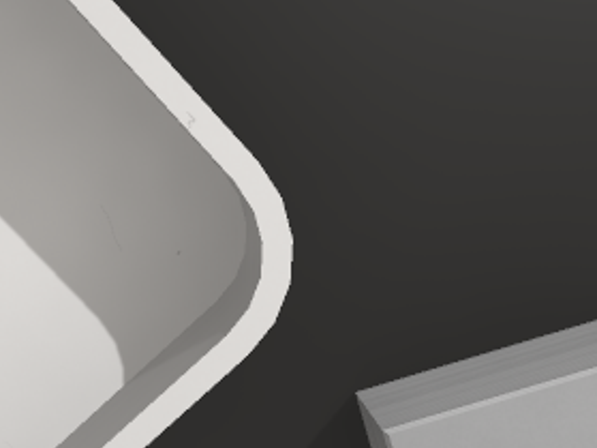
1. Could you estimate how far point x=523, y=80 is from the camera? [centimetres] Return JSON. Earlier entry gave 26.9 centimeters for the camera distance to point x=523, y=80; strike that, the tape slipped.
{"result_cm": 21}
